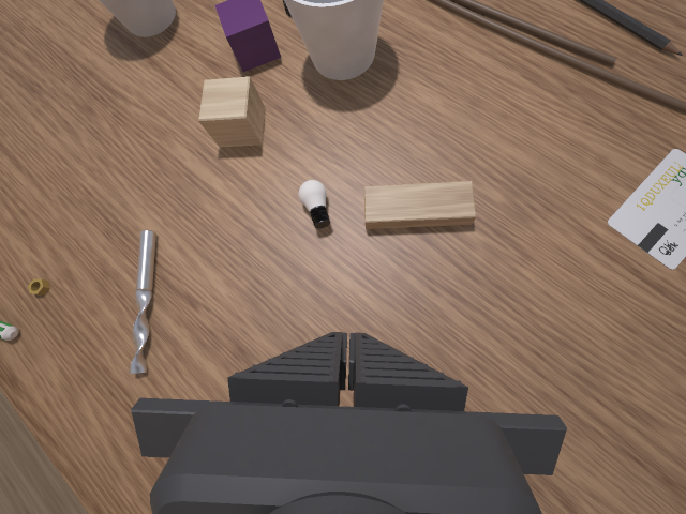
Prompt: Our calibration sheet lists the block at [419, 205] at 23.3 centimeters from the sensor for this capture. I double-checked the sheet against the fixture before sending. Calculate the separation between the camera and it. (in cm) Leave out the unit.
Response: 23.3

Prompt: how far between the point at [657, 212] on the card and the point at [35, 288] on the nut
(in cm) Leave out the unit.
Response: 43.7

